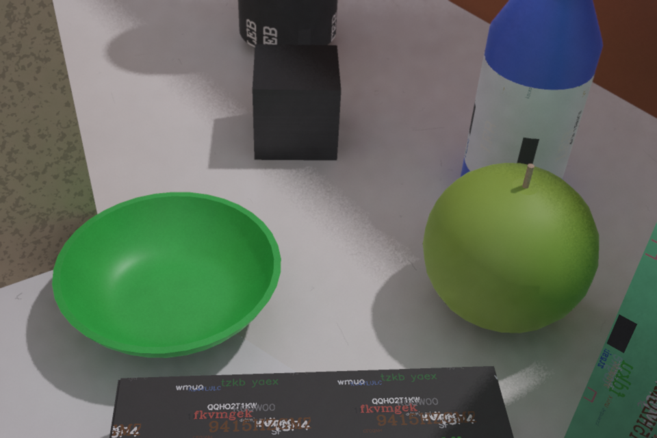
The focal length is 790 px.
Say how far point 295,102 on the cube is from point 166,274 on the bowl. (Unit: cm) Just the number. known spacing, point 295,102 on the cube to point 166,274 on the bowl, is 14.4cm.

14.4

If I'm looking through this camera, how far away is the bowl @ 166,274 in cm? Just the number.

45.5

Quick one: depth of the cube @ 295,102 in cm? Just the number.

51.7

